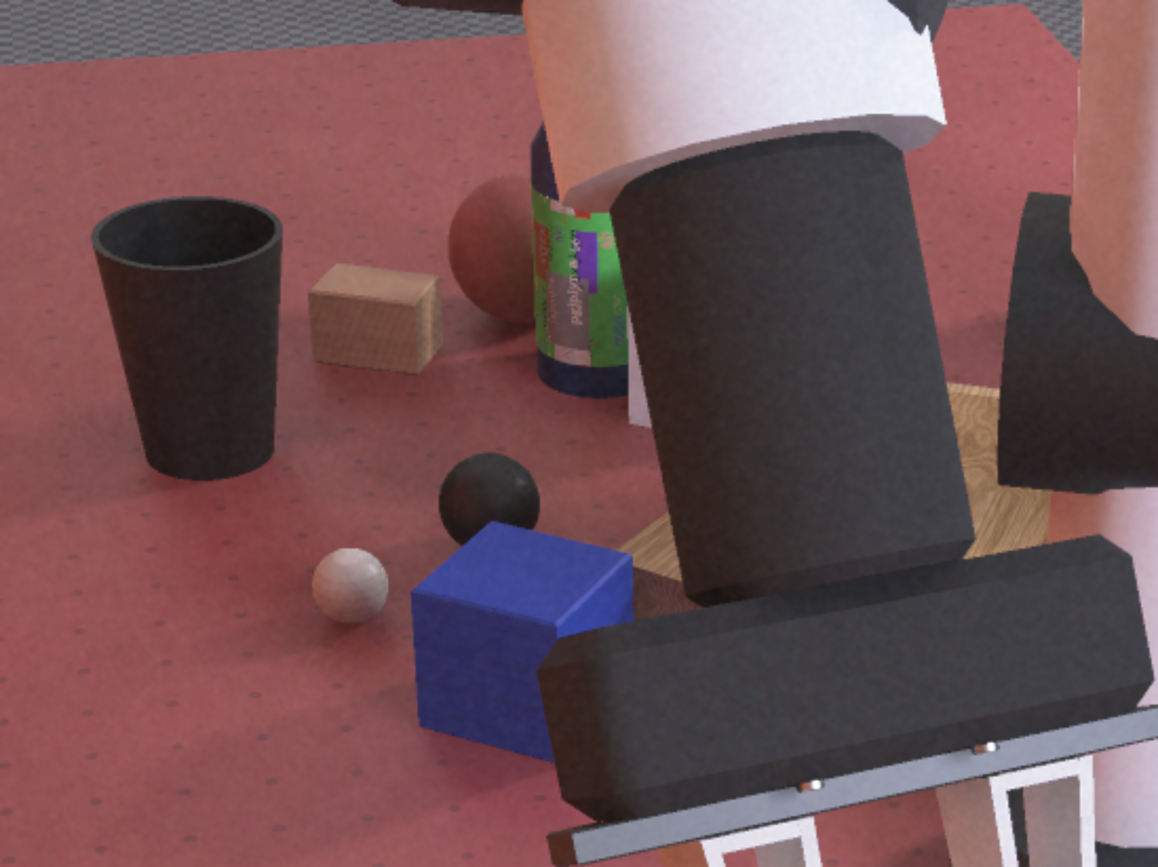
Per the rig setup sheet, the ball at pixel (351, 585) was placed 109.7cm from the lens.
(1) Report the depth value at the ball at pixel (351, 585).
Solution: 109.7cm.
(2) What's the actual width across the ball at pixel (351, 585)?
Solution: Around 2.7cm.
